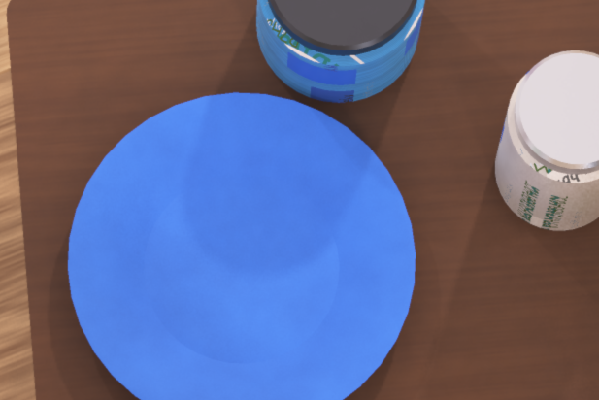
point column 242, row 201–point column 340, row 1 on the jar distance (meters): 0.13
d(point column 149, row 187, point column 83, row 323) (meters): 0.08
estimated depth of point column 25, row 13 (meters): 2.45
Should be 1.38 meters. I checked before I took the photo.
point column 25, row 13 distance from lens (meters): 1.38
